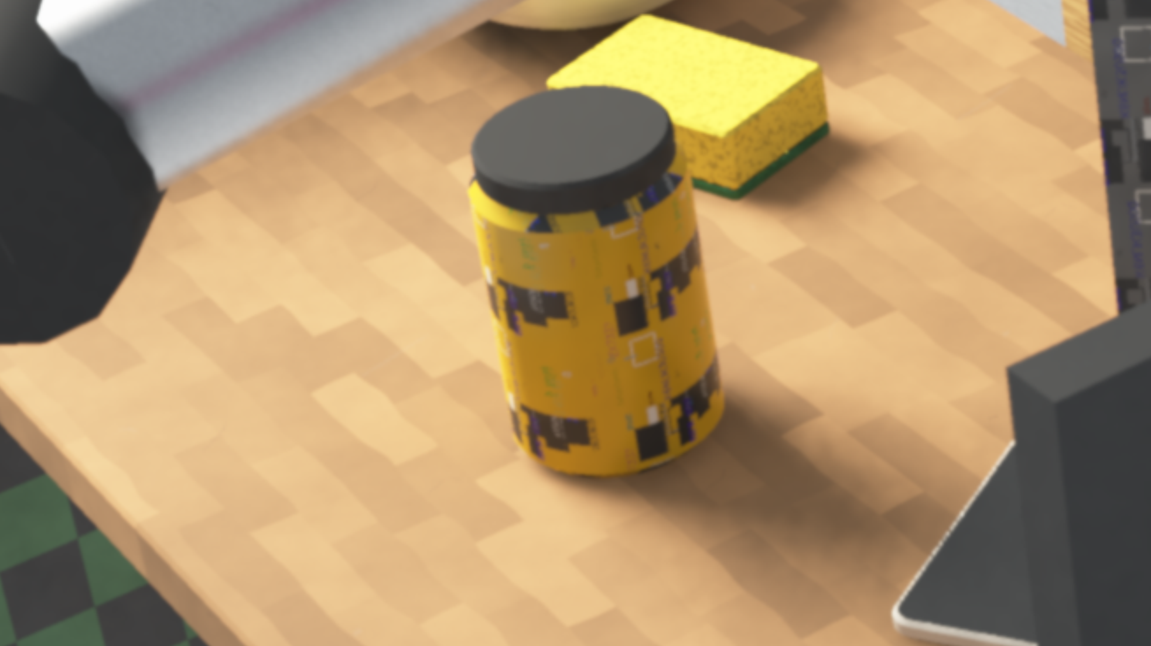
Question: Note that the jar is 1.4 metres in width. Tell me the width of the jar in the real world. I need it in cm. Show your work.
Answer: 1.4 metres can't be right, so I'll go by the picture.
Depth ~ 171.1 cm
Endpoints: (488, 297), (704, 264)
Apparent span = sqrt((704 - 488)**2 + (297 - 264)**2) = 219 px
Focal length ~ 4250 px
Physical span = depth * apparent span / focal length = 171.1 * 219 / 4250 = 8.8 cm
